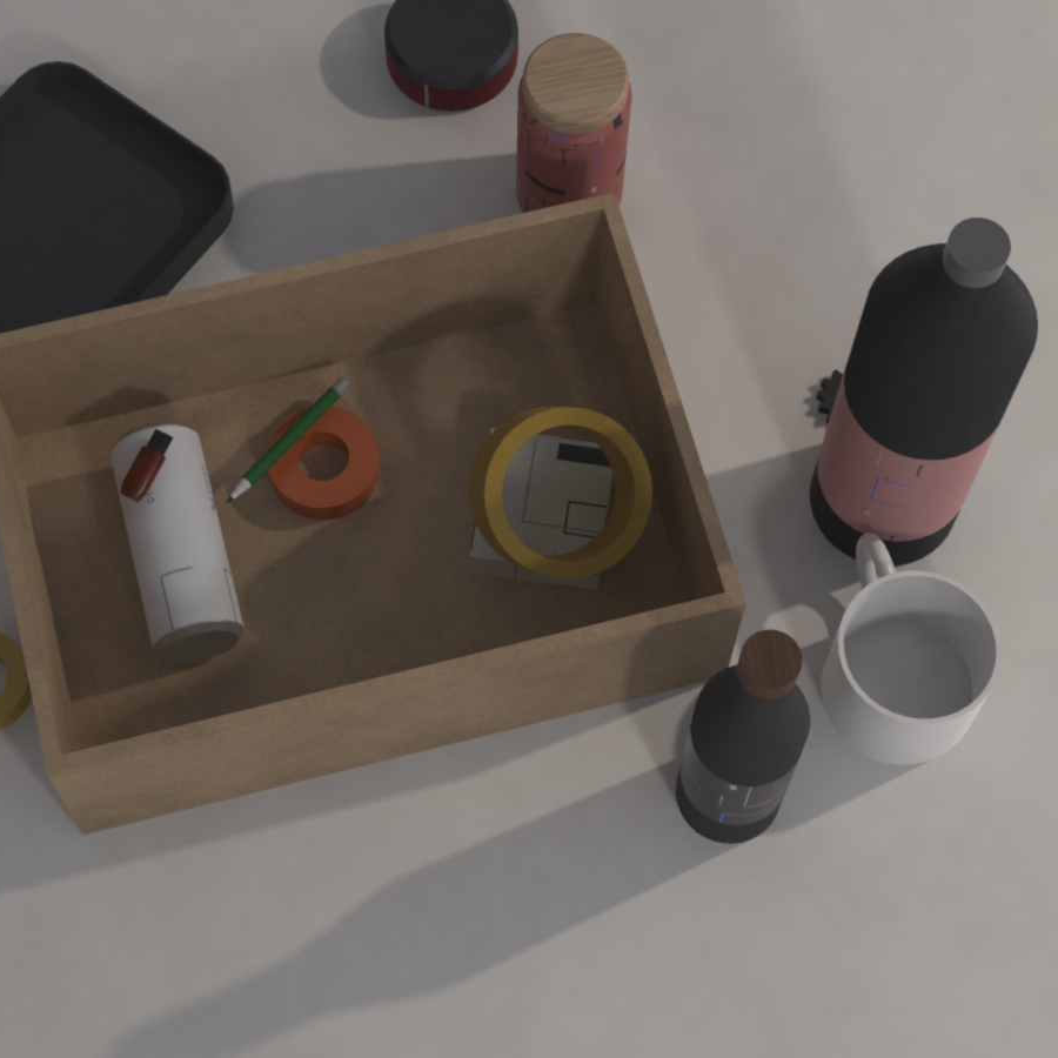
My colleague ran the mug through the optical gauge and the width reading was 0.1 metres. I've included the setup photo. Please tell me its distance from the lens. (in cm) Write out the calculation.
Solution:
True size ≈ 10.0 cm (your figure)
Opposite edges: (836, 636), (994, 679)
Size in pixels = sqrt((994 - 836)^2 + (679 - 636)^2) = 164 px
Focal length ≈ 2470 px
Distance from the camera = focal length * true size / size in pixels = 2470 * 10.0 / 164 = 150.6 cm
